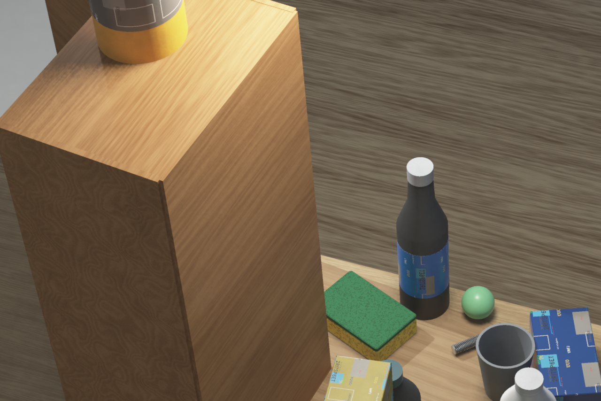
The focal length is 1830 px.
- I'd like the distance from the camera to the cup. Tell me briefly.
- The depth at the cup is 2.12 metres.
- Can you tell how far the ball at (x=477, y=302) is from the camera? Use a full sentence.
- The ball at (x=477, y=302) has a depth from the camera of 2.17 metres.
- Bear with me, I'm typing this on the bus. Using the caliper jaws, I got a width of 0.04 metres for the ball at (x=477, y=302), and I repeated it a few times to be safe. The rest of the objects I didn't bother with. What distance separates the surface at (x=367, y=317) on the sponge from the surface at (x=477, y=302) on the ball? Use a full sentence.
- The direct distance between the surface at (x=367, y=317) on the sponge and the surface at (x=477, y=302) on the ball works out to 0.13 metres.
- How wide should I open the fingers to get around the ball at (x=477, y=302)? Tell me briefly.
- The width of the ball at (x=477, y=302) is 0.04 metres.
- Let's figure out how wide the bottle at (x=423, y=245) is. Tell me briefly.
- Edge to edge, the bottle at (x=423, y=245) spans 0.06 metres.
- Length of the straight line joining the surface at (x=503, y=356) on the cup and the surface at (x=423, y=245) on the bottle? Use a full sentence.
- In the real scene, the surface at (x=503, y=356) on the cup and the surface at (x=423, y=245) on the bottle are separated by 0.16 metres, point to point.
